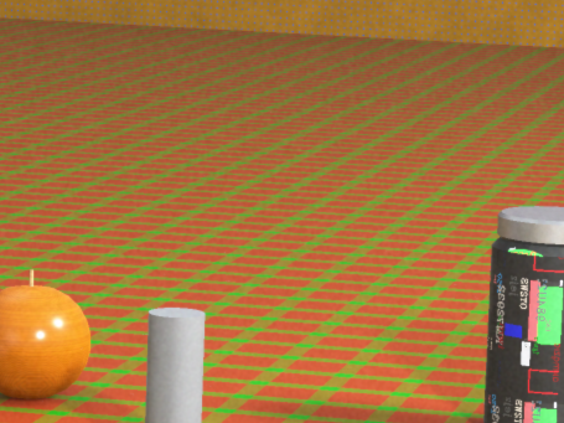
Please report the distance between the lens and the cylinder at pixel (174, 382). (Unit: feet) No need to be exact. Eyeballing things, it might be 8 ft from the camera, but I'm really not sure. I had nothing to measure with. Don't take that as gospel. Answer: 5 ft
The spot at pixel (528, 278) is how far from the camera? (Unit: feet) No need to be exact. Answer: 6 ft
